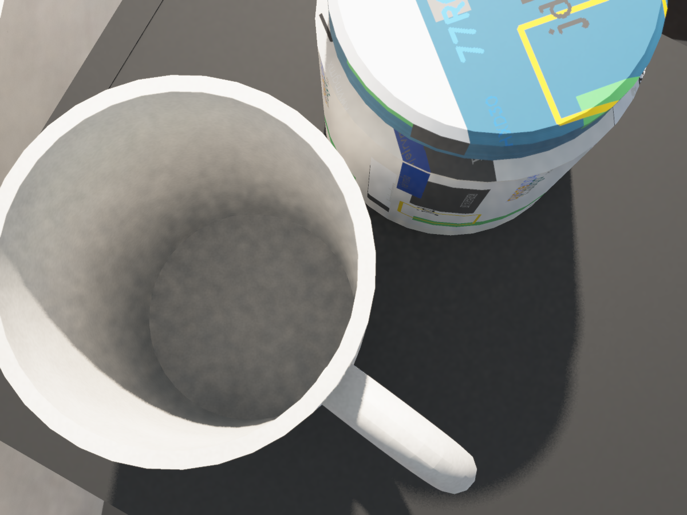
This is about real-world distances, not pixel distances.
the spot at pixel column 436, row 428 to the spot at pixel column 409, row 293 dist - 100 millimetres
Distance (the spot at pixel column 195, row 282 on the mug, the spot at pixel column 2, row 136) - 357 millimetres
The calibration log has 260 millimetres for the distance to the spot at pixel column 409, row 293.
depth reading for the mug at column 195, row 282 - 257 millimetres
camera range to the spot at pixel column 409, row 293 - 260 millimetres
